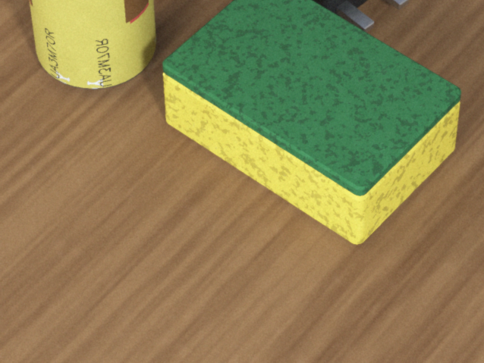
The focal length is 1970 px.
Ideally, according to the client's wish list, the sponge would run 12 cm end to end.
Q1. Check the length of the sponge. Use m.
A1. 0.115 m.

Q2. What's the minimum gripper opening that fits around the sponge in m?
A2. 0.078 m.

